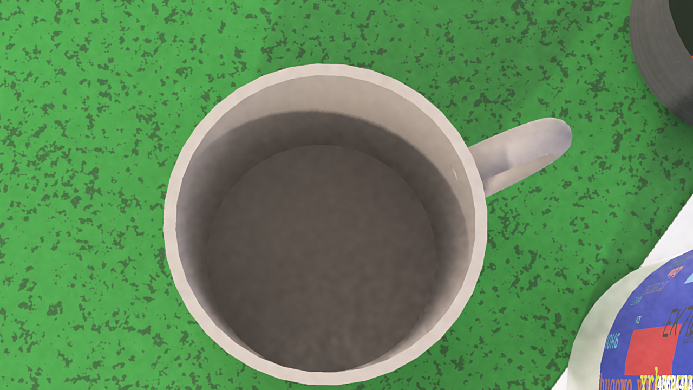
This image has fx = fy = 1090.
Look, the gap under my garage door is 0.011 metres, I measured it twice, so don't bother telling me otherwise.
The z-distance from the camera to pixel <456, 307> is 0.27 metres.
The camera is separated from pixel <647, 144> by 0.37 metres.
